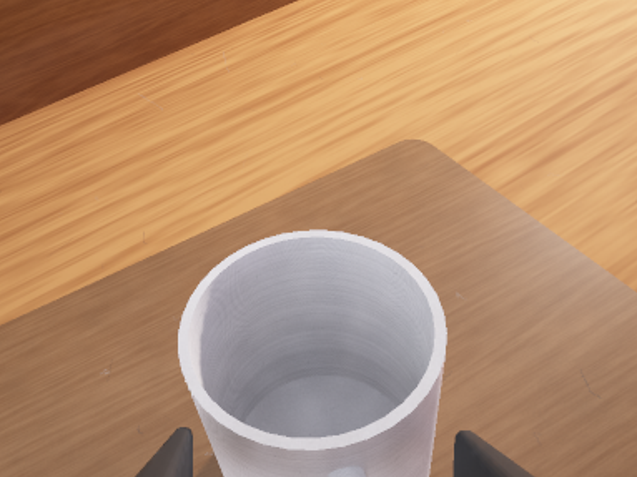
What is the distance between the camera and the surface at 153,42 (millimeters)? 624
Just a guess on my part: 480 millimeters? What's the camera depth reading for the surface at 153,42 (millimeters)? 624
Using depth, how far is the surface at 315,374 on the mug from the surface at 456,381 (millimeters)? 55
